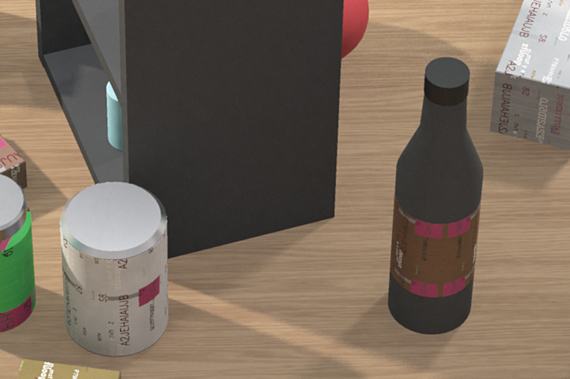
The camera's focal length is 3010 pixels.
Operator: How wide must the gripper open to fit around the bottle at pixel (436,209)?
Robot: Around 0.2 ft.
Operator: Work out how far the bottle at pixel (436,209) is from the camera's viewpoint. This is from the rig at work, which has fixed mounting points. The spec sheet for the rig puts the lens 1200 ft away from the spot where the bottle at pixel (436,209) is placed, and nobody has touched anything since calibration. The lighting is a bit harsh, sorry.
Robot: Roughly 6.7 ft. The 1200 ft figure must have the wrong number or unit.
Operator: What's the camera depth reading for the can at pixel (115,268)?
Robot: Around 6.8 ft.
